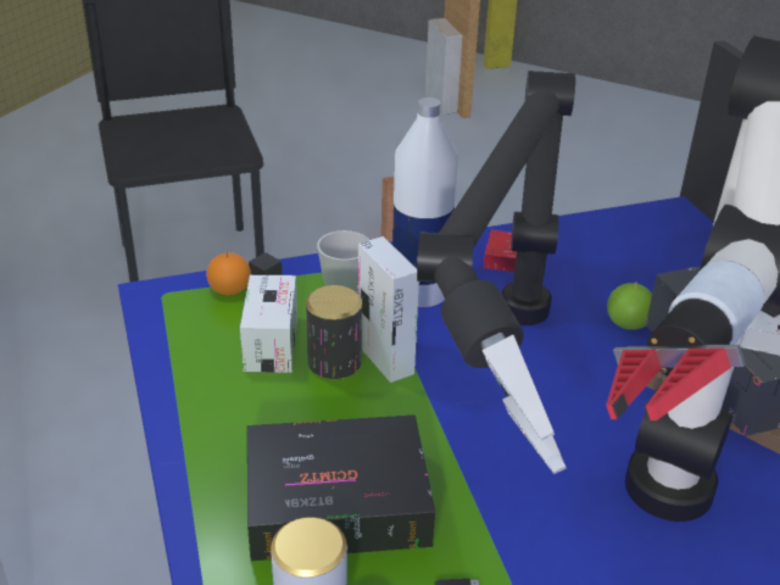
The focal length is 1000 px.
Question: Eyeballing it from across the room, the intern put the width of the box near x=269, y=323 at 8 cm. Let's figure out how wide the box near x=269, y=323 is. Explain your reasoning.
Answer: Depth ≈ 133.6 cm
Opposite edges: (240, 324), (296, 324)
Size in the image = 296 − 240 = 56 px
Physical size = depth × size in the image / focal length = 133.6 × 56 / 1000 = 7.5 cm
